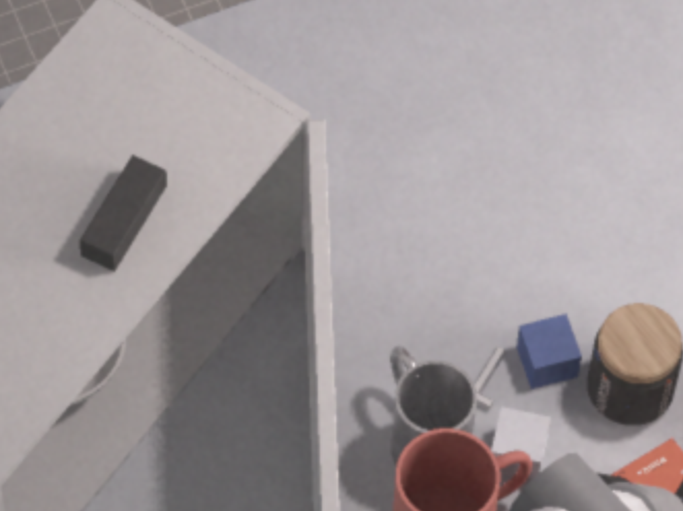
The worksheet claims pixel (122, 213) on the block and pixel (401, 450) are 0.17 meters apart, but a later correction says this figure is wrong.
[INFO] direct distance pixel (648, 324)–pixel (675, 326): 0.02 meters.
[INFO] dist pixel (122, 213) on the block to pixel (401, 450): 0.32 meters.
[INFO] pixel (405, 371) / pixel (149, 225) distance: 0.25 meters.
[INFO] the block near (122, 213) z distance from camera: 2.67 meters.
